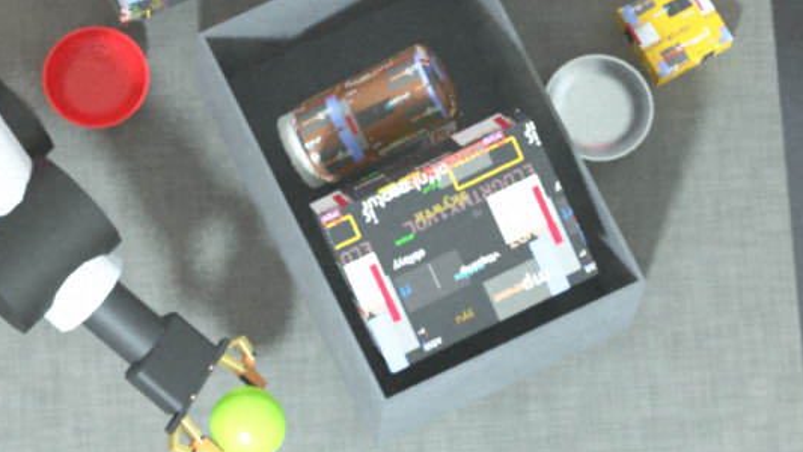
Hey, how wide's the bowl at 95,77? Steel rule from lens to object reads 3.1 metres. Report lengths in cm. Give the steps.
Depth ~ 310.0 cm (from the question)
Opposite edges: (42, 77), (148, 77)
Apparent size = 148 - 42 = 106 px
Focal length ~ 4490 px
Physical size = depth * apparent size / focal length = 310.0 * 106 / 4490 = 7.3 cm
